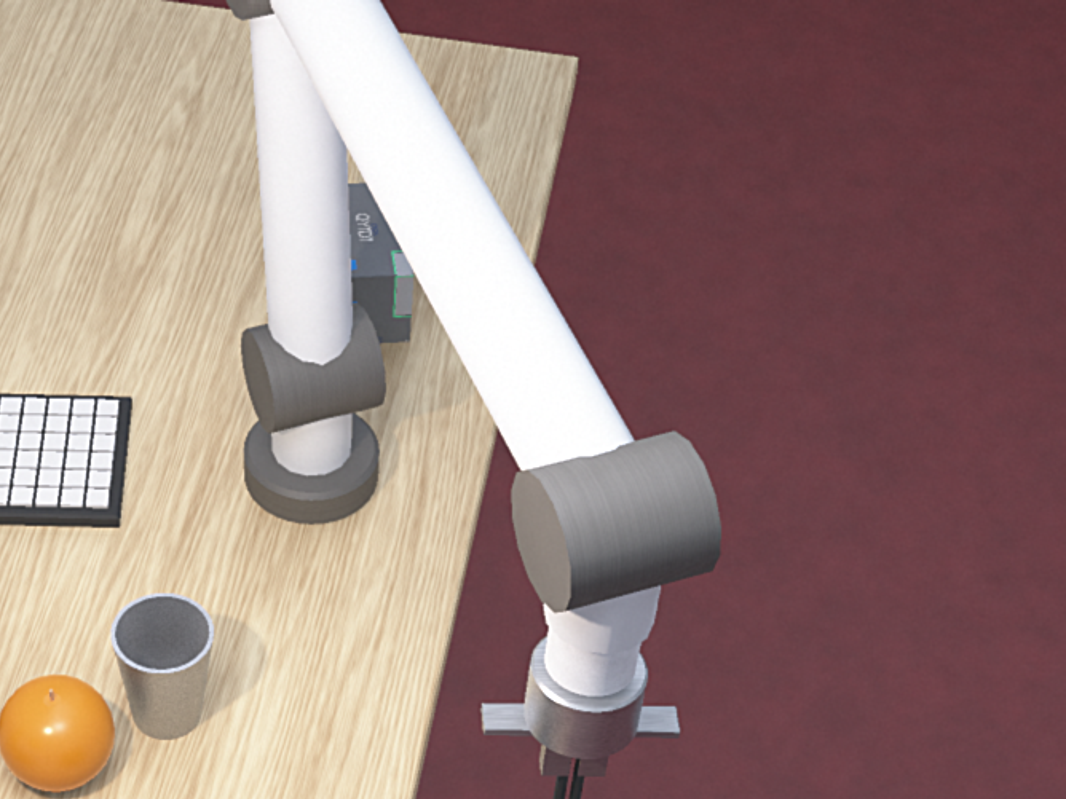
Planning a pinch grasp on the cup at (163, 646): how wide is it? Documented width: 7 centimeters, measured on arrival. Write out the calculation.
Real span = 7.0 cm, as given
No estimate is needed, so the answer is 7.0 cm.
